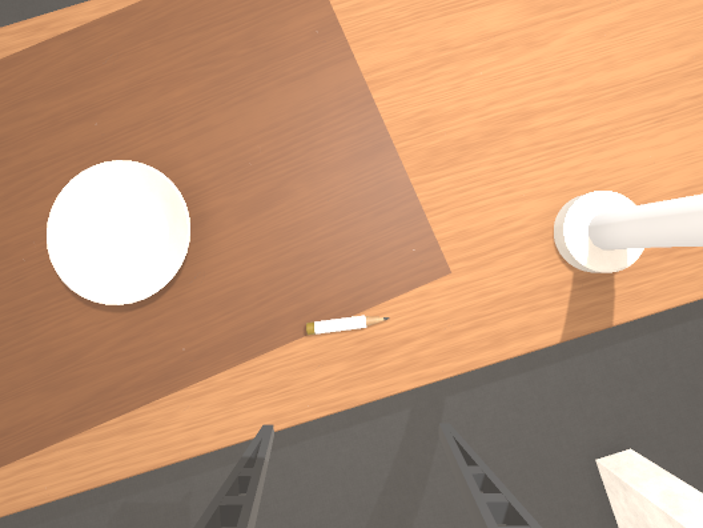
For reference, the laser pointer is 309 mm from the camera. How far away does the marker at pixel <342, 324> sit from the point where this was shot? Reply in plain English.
Depth: 376 mm.

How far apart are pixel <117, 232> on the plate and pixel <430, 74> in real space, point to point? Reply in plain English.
~409 mm

